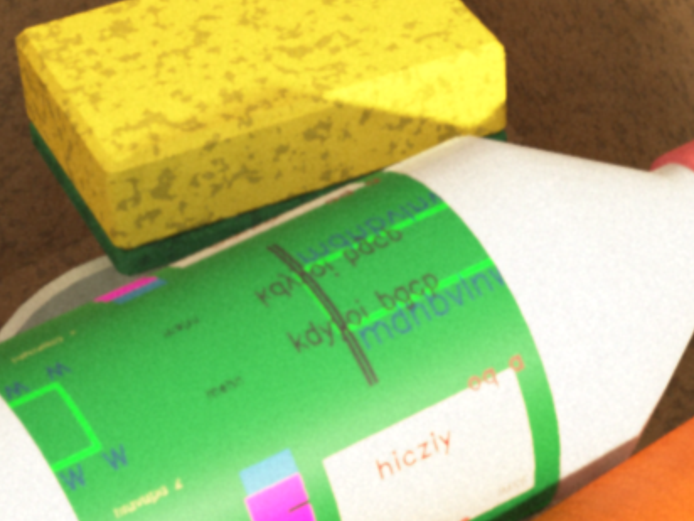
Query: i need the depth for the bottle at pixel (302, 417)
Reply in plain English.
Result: Close to 45.9 cm.
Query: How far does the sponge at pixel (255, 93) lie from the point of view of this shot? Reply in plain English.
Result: It's about 56 cm away.
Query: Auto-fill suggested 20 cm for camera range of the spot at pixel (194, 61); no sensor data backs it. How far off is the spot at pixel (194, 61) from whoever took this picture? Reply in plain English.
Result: It's about 57 cm away.
